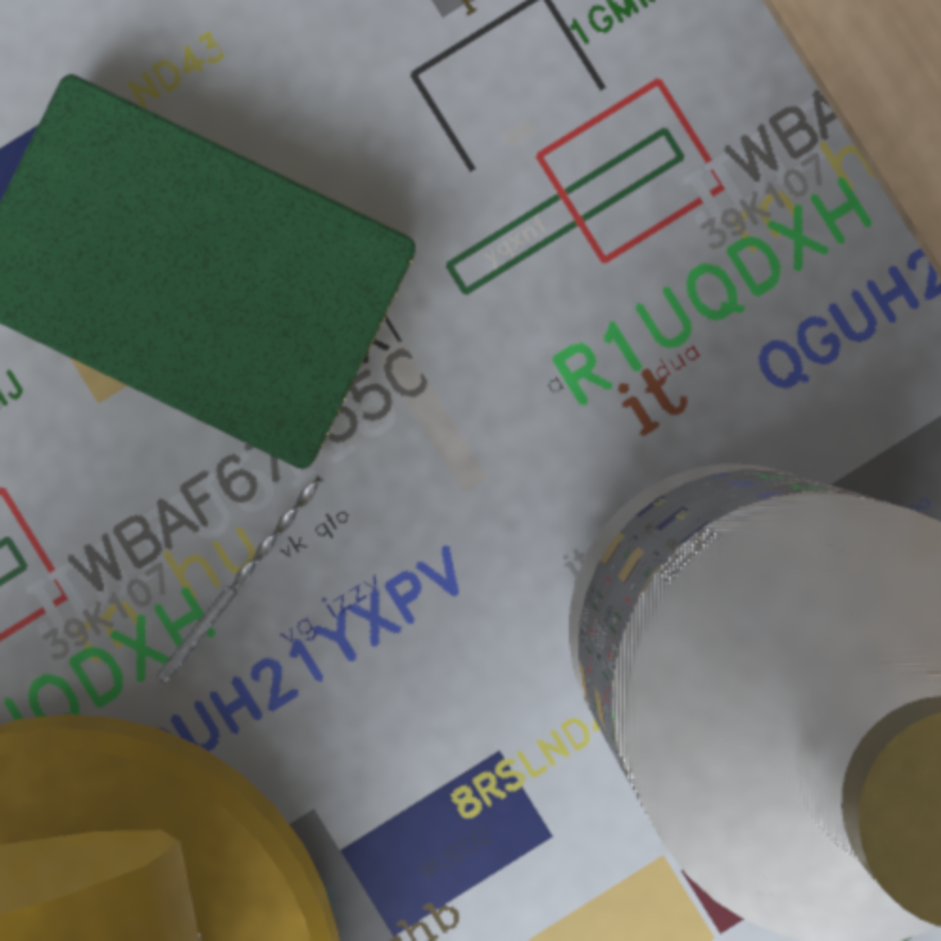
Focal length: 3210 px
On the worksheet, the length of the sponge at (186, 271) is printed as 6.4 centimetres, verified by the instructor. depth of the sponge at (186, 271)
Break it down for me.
Real size ≈ 6.4 cm, as given
Edge pixels: (10, 185), (363, 357)
Apparent size = sqrt((363 - 10)^2 + (357 - 185)^2) = 393 px
Distance = focal length * real size / apparent size = 3210 * 6.4 / 393 = 52.3 cm
